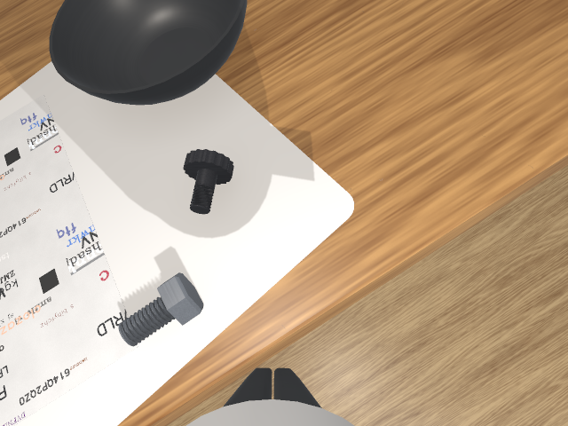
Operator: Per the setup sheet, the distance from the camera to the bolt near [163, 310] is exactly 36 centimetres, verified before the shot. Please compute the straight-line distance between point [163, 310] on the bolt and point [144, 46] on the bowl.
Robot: around 33.6 centimetres
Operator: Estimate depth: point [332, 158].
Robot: around 41.4 centimetres
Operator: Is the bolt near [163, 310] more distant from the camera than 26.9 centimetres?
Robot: yep
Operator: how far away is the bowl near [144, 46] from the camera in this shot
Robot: around 53 centimetres
